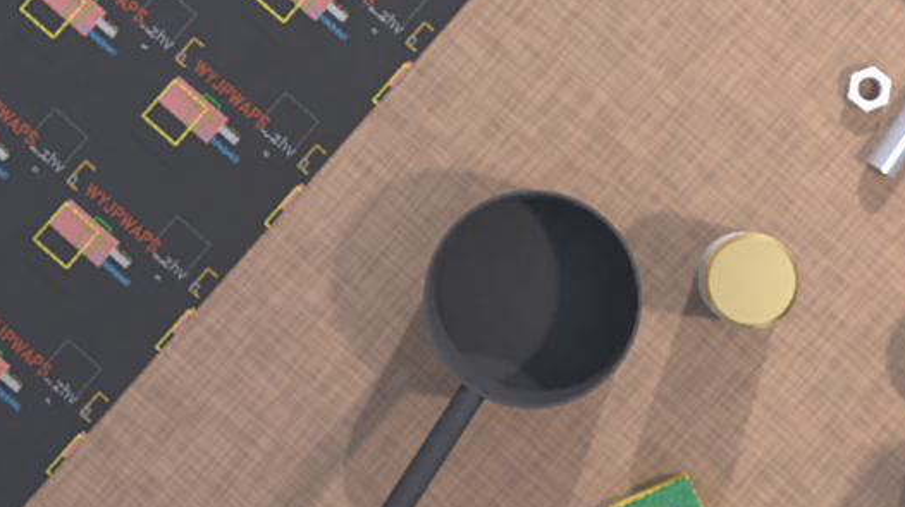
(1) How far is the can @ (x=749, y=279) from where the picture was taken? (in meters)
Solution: 1.39
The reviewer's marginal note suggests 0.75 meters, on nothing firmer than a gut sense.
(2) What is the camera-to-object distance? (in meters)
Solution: 1.39
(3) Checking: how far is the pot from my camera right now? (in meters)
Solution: 1.5
